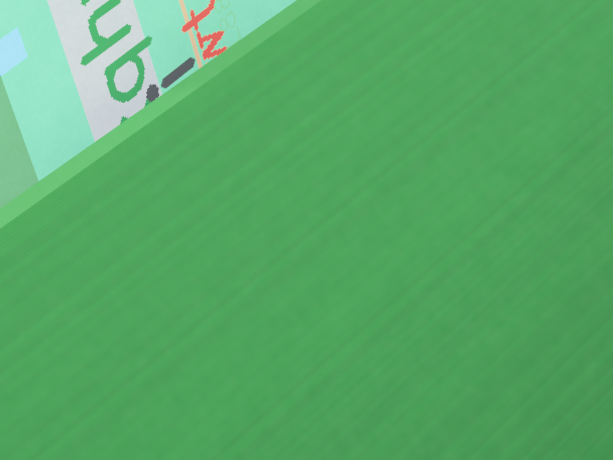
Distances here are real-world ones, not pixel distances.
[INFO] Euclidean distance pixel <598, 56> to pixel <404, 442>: 8.4 cm
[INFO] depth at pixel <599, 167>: 36.3 cm
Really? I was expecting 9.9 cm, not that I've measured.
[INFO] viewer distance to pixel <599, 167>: 36.3 cm
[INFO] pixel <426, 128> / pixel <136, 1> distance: 5.8 cm
